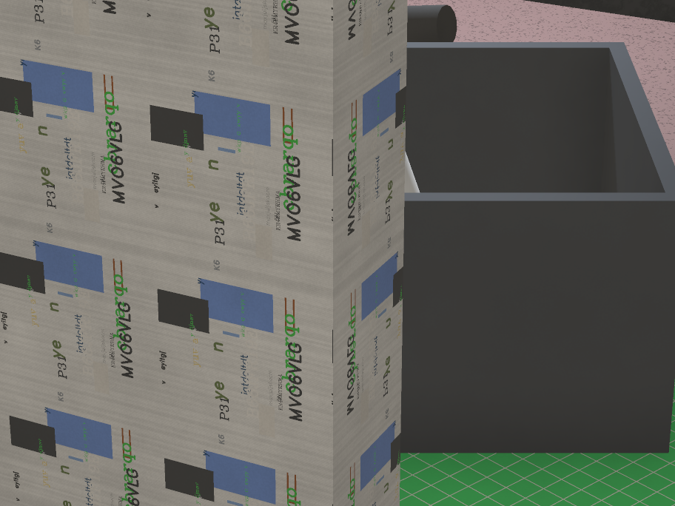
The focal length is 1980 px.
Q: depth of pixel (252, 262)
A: around 26.9in
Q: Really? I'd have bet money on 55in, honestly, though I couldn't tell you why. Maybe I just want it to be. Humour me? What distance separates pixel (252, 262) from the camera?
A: around 26.9in
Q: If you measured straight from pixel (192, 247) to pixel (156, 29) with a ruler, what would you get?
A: around 3.1in
